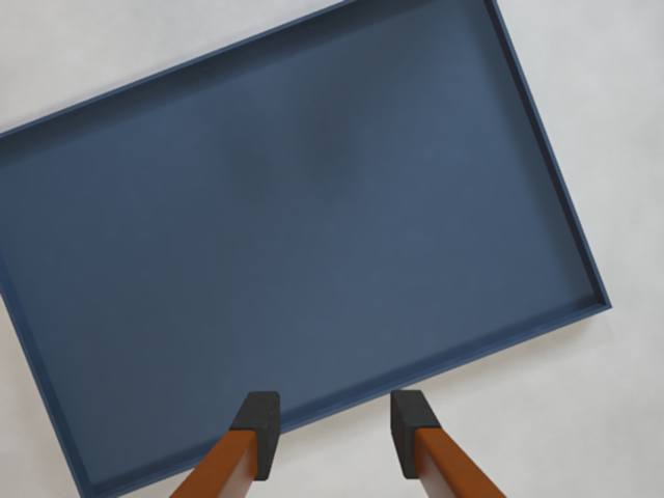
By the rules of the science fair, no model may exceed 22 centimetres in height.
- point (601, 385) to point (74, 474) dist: 30.6 centimetres
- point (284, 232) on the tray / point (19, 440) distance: 19.8 centimetres
